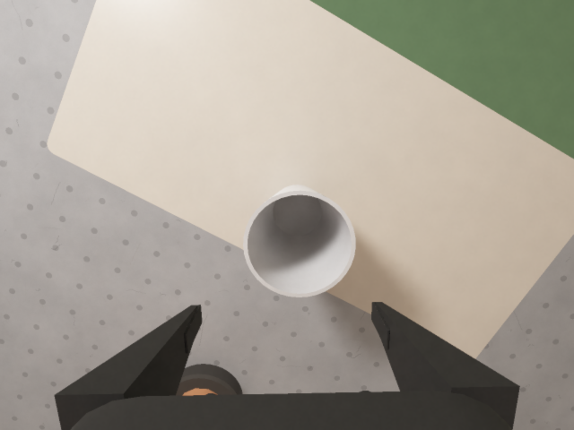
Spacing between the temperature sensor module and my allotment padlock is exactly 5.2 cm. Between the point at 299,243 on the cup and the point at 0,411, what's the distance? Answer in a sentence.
My estimate is 44 cm.
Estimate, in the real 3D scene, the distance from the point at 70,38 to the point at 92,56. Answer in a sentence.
My estimate is 2.5 cm.
